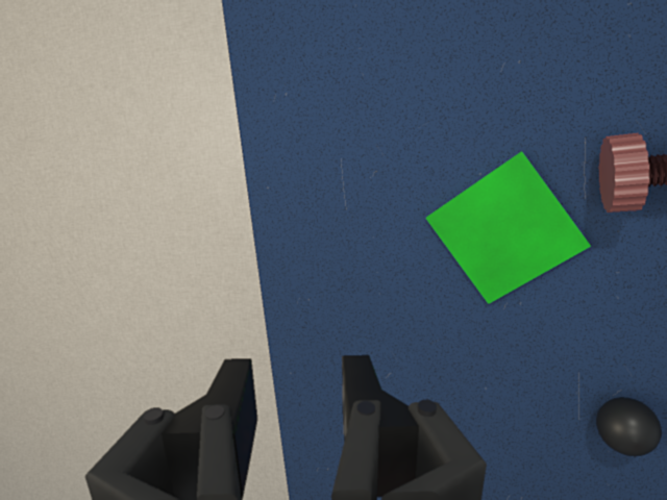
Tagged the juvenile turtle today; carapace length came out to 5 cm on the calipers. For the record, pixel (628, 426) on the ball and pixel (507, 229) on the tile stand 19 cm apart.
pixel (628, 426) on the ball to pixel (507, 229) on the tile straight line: 19 cm
